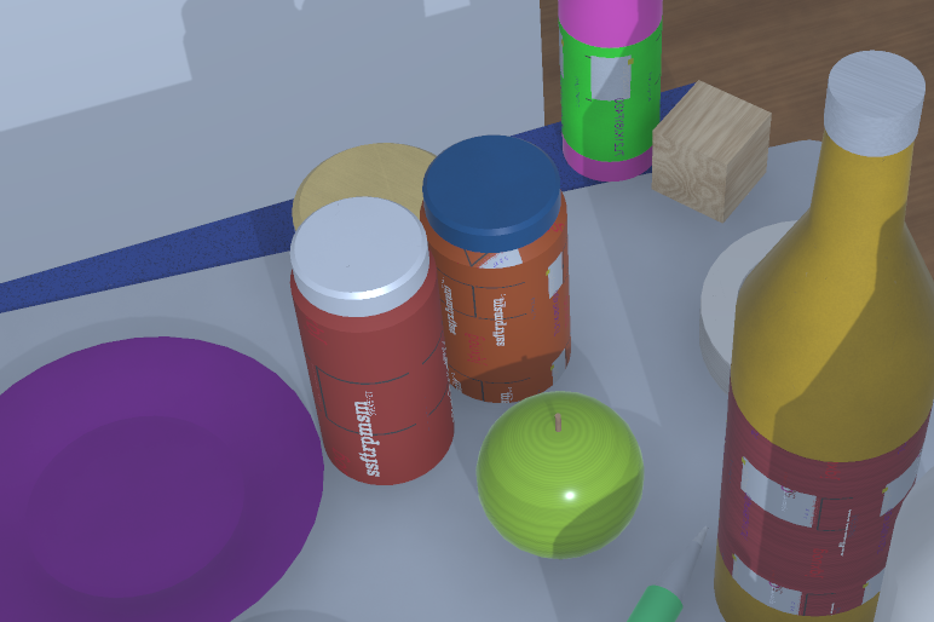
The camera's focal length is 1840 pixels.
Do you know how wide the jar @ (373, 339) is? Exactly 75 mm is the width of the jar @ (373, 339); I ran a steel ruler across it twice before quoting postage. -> It's 75 mm, as stated.
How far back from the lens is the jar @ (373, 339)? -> Depth: 961 mm.
